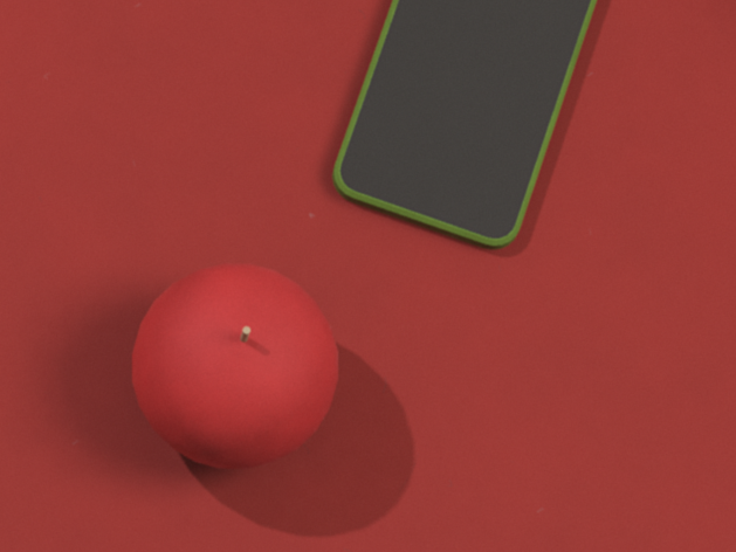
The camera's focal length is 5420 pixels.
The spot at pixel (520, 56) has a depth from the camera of 1.9 m.
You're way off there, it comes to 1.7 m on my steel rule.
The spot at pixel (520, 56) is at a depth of 1.7 m.
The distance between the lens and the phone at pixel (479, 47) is 1.7 m.
